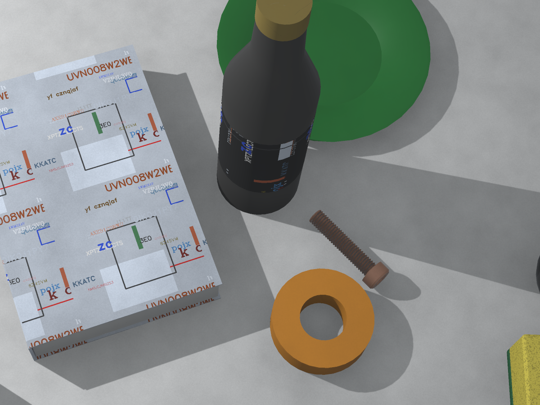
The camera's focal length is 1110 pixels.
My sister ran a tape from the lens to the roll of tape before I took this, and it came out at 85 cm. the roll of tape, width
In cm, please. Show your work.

Depth = 85.0 cm (your figure)
Opposite edges: (274, 302), (369, 340)
Apparent size = √((369 − 274)² + (340 − 302)²) = 102 px
Real size = depth × apparent size / focal length = 85.0 × 102 / 1110 = 7.8 cm
